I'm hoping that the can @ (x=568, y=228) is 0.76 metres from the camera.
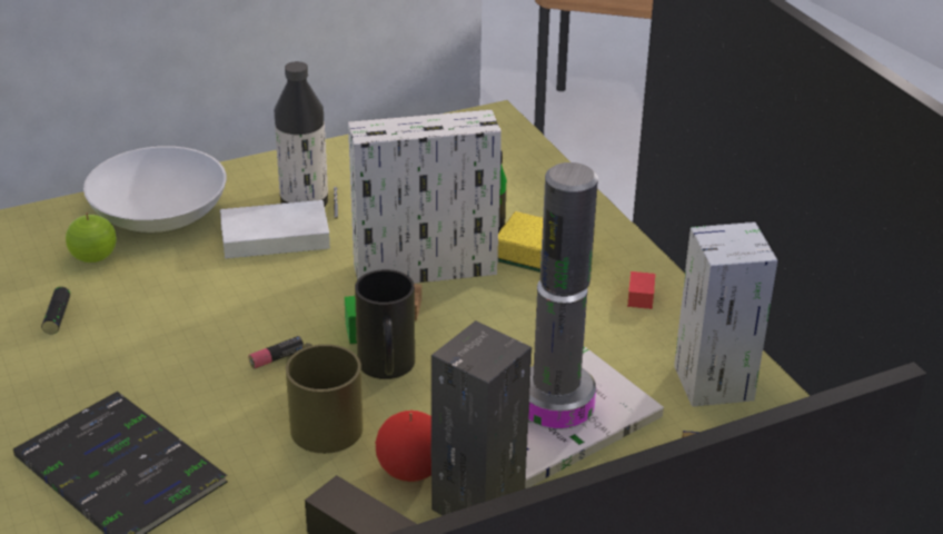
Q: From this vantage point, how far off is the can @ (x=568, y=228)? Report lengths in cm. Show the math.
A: Physical size ≈ 14.0 cm
Endpoints: (563, 295), (572, 163)
Apparent size = √((572 − 563)² + (295 − 163)²) = 132 px
Focal length ≈ 1450 px
Depth = focal length × physical size ÷ apparent size = 1450 × 14.0 ÷ 132 = 153.8 cm
